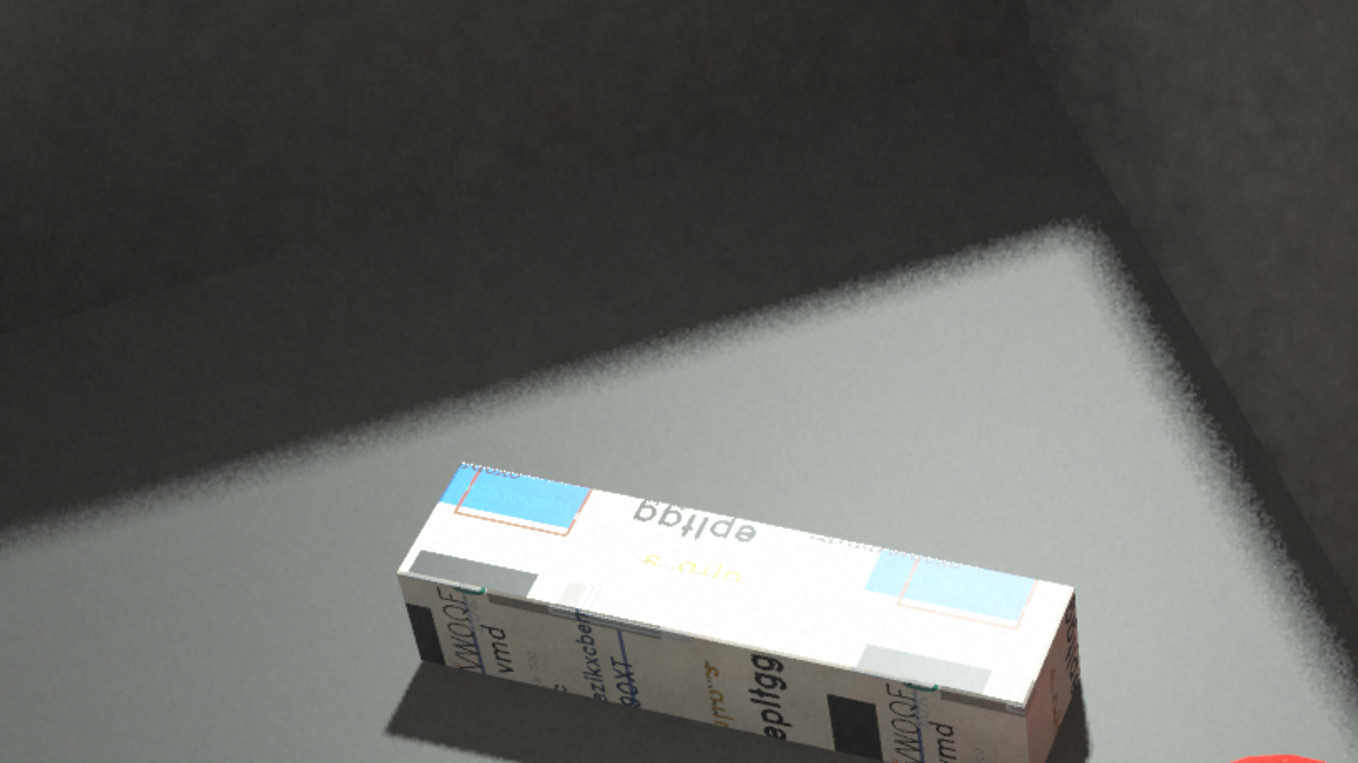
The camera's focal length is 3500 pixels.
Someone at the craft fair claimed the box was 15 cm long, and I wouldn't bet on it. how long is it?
18.7 cm
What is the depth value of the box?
94.2 cm
